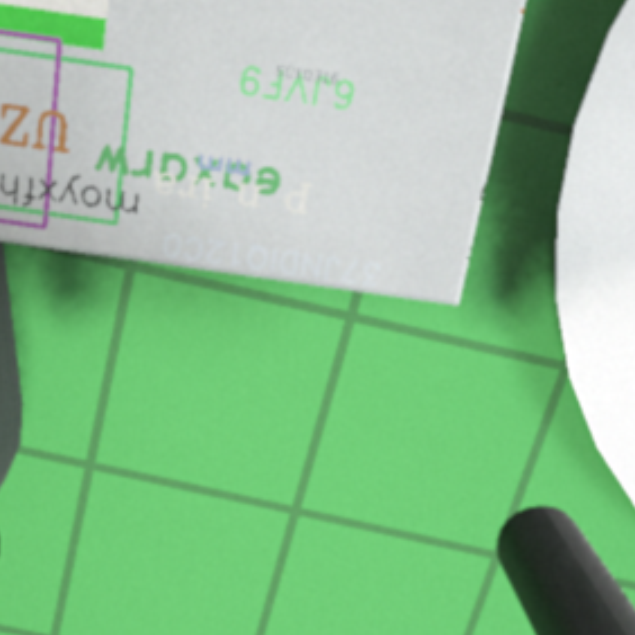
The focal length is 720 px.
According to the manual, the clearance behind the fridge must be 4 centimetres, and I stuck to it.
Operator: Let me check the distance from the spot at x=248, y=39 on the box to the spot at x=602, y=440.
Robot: about 13.5 centimetres
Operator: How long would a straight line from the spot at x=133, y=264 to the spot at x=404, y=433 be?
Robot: about 8.3 centimetres
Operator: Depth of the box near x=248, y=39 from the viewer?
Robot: about 9.1 centimetres
